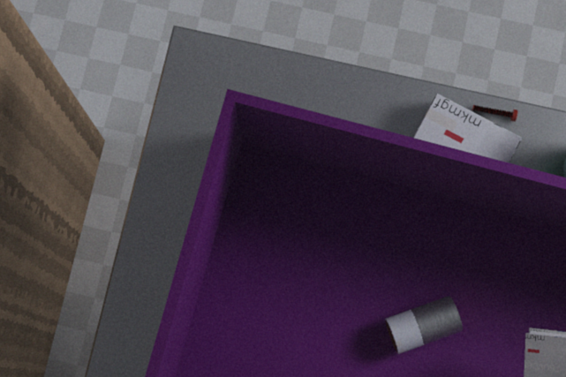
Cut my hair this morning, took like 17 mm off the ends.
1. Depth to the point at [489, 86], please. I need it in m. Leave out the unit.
2.04
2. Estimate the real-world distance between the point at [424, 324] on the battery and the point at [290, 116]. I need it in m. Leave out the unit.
0.236
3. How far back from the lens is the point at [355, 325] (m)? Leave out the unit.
1.178
